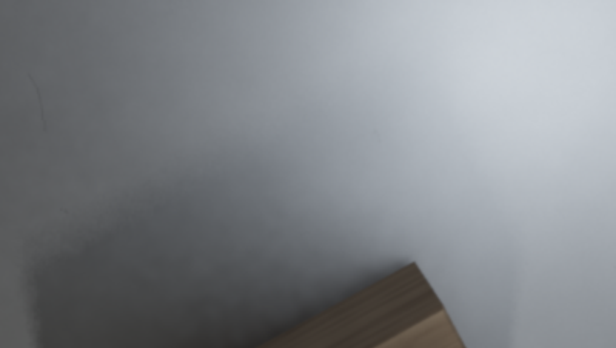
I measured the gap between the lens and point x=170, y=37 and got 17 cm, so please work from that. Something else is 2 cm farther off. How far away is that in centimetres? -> 19
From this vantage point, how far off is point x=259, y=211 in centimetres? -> 17.9
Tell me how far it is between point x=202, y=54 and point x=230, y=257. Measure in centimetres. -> 5.3
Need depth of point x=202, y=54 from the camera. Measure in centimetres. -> 17.1
